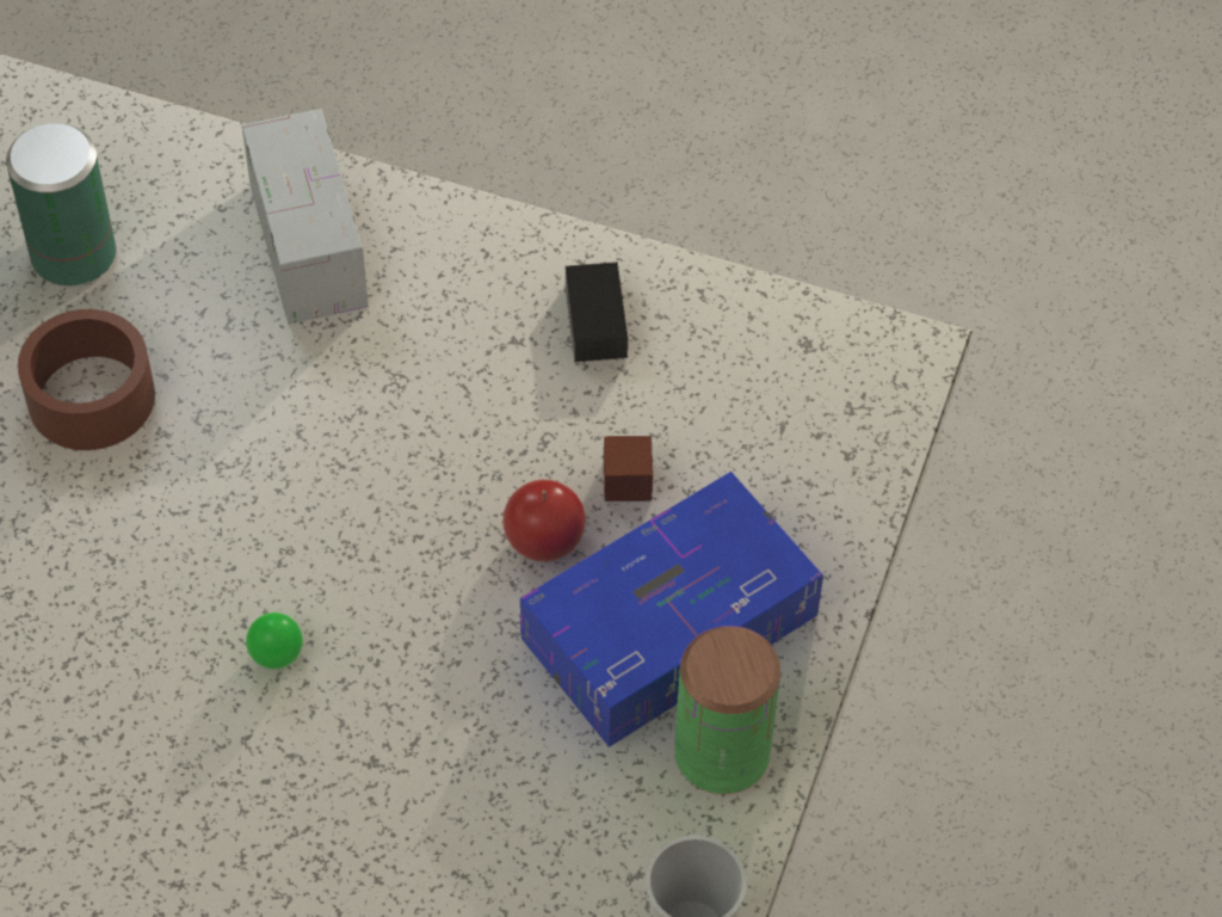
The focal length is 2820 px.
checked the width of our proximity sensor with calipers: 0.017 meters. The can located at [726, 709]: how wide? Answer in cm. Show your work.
Depth ≈ 185.2 cm
Opposite edges: (678, 706), (774, 713)
Apparent span = √((774 - 678)² + (713 - 706)²) = 96 px
Real span = depth × apparent span / focal length = 185.2 × 96 / 2820 = 6.3 cm
